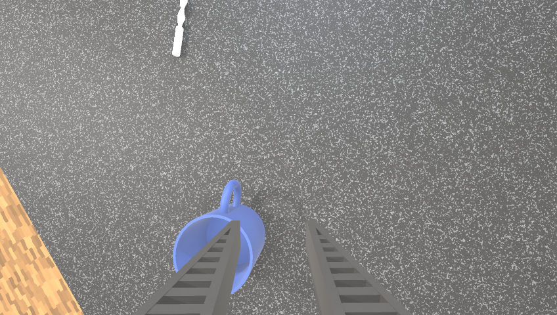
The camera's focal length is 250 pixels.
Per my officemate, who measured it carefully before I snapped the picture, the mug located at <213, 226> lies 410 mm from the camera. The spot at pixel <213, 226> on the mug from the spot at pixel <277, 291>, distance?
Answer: about 150 mm
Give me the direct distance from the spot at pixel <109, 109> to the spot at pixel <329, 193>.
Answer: about 419 mm
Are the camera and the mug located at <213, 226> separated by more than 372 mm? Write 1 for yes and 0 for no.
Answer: 1
